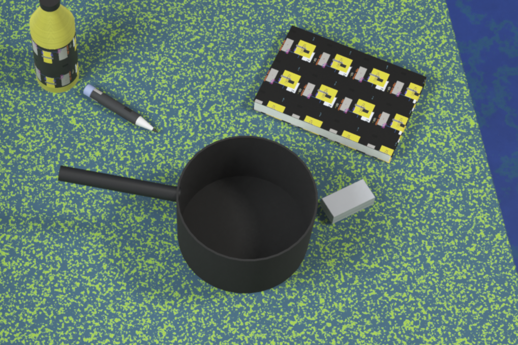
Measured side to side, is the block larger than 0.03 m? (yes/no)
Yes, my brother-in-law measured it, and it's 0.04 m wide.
yes
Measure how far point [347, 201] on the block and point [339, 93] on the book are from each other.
I get 0.19 m.
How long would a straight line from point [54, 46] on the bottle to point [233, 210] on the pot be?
Straight line: 0.36 m.
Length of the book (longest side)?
0.23 m.
